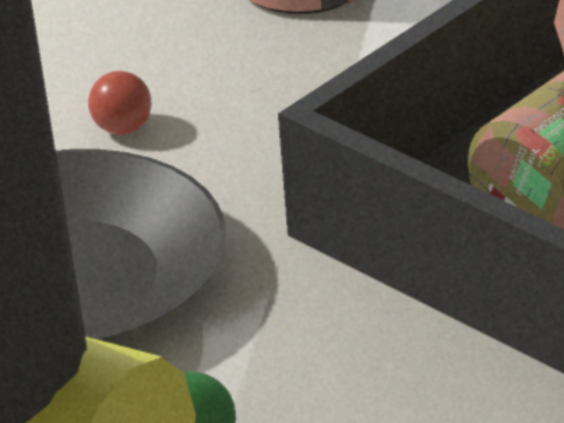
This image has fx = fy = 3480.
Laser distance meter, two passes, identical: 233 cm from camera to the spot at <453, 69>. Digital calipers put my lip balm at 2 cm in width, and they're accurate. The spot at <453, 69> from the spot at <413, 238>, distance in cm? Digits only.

18

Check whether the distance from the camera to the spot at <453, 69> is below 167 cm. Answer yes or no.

no

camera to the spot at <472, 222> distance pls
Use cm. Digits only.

214

